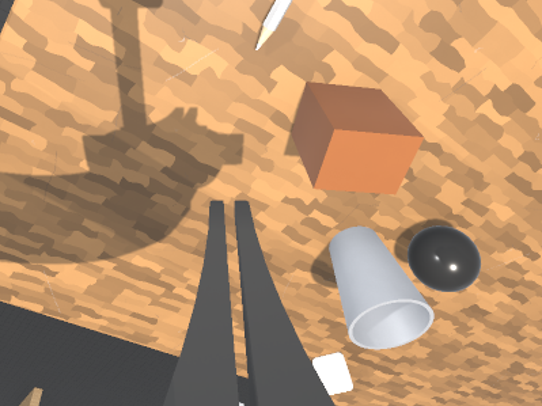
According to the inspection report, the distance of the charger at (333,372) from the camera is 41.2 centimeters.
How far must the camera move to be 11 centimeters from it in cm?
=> 30.2 centimeters
